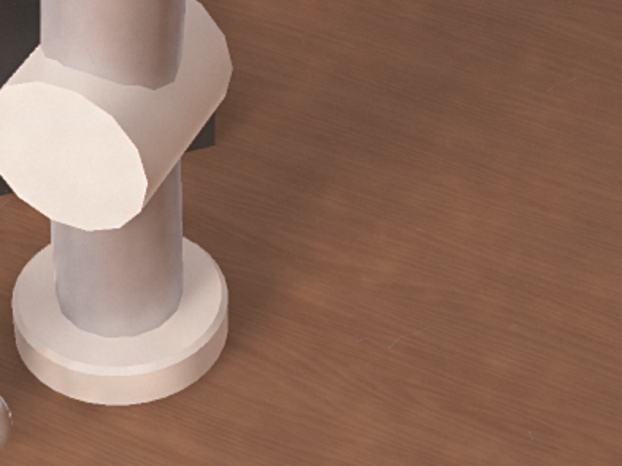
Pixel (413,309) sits 131.8 centimeters from the camera.
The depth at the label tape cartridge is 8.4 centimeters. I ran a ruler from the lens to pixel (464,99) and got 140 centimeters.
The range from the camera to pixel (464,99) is 140 centimeters.
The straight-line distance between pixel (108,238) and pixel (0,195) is 21.7 centimeters.
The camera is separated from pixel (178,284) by 118 centimeters.
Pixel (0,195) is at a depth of 131 centimeters.
